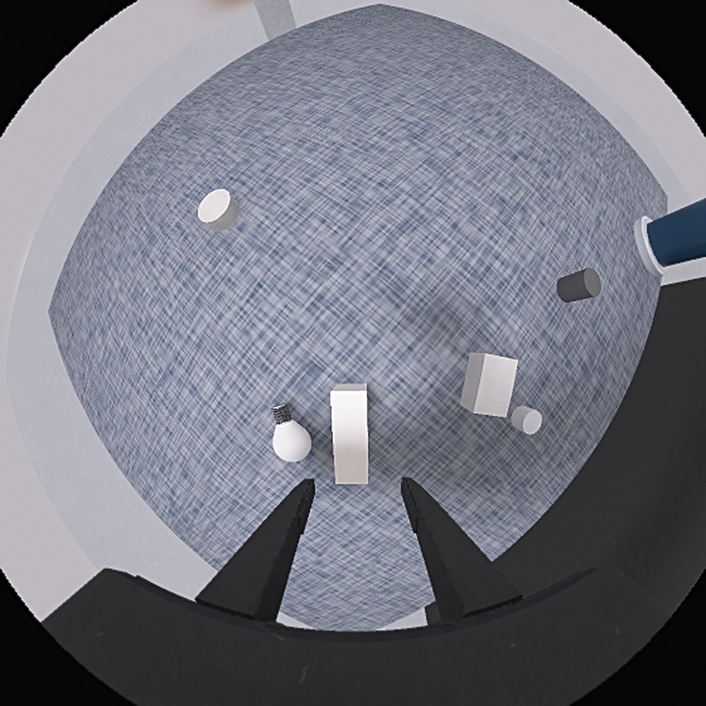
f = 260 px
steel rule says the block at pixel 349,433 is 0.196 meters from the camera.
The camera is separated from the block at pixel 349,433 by 0.196 meters.
